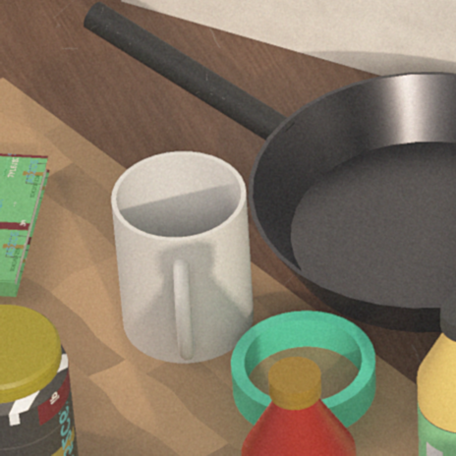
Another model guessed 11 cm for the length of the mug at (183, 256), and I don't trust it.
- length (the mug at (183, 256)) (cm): 14
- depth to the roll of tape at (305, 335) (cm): 229
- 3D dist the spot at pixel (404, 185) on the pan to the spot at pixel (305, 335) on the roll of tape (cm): 17
